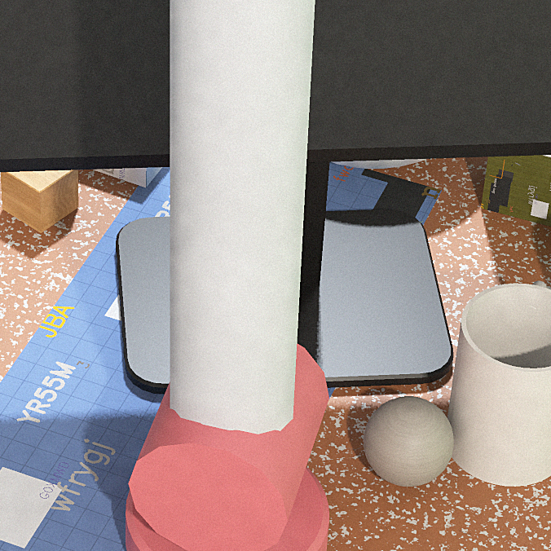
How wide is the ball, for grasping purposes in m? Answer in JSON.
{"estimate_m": 0.06}
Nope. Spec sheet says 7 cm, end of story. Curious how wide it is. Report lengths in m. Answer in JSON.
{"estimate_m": 0.07}
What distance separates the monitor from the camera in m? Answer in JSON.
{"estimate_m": 1.79}
